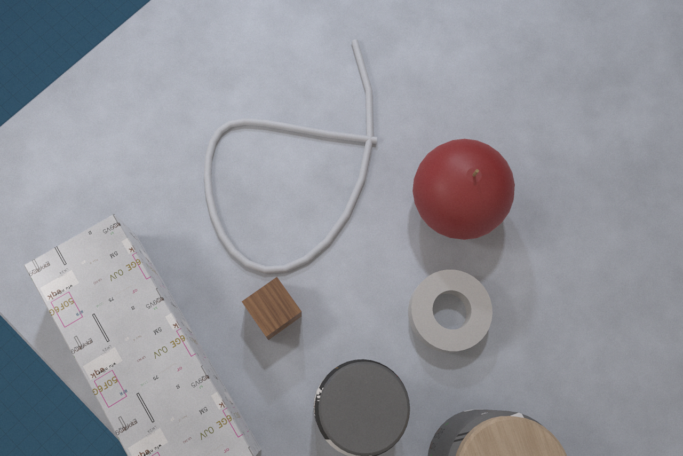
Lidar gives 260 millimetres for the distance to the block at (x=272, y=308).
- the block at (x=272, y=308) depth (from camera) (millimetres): 260
